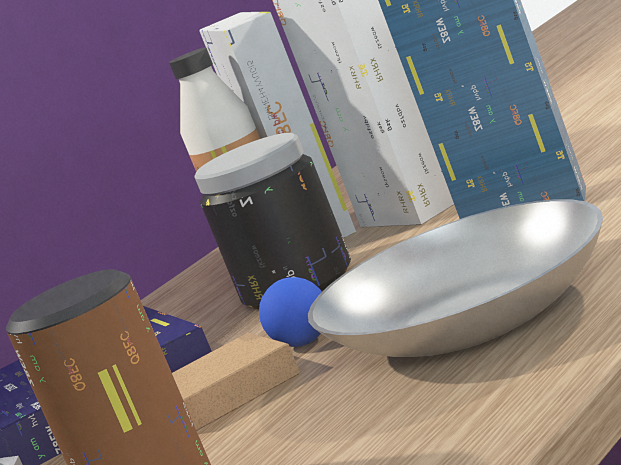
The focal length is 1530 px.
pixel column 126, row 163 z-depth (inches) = 61.7
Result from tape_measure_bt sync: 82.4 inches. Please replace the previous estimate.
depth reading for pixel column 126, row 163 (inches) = 82.4
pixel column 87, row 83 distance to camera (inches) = 81.1
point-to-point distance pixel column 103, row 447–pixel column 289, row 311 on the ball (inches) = 11.2
